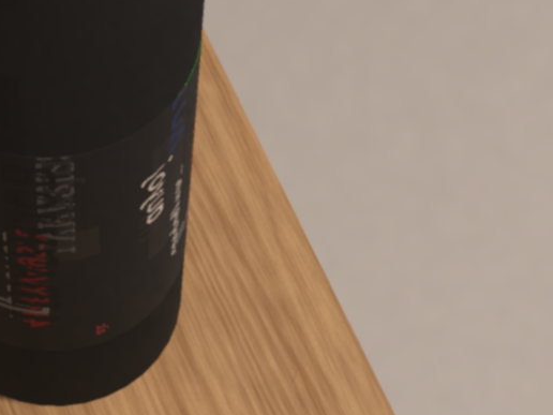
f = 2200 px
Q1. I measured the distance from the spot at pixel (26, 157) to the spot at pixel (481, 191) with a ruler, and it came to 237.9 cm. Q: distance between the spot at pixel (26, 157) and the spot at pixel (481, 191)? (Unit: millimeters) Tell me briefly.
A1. 2379 millimetres

